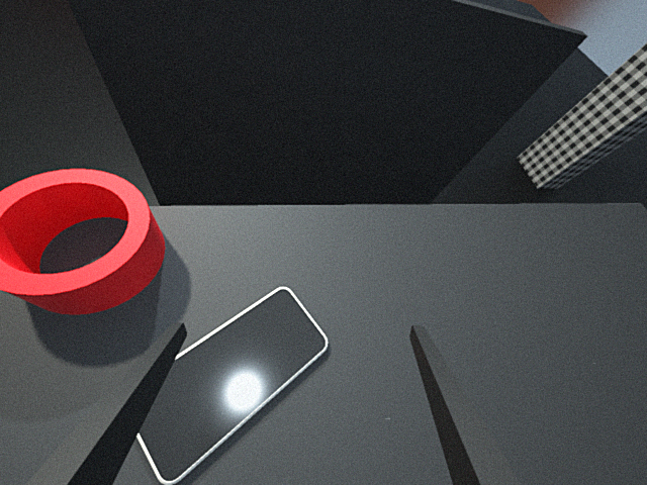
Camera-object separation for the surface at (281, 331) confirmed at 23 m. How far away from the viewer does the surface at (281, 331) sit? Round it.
About 23 cm, going by the photo. Is 23 m a typo?
